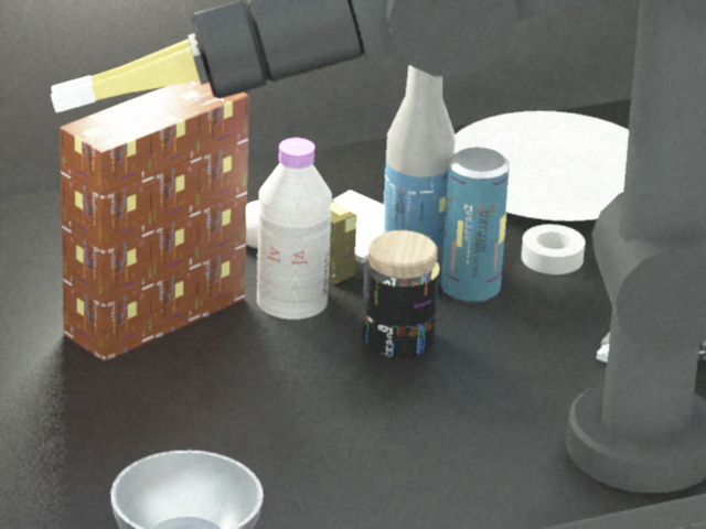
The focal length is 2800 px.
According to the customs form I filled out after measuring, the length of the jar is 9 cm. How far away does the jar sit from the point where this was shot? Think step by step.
Actual size ≈ 9.0 cm (your figure)
Endpoints: (397, 357), (403, 231)
Size in the image = √((403 - 397)² + (357 - 231)²) = 126 px
Depth = focal length · actual size / size in the image = 2800 · 9.0 / 126 = 200.0 cm
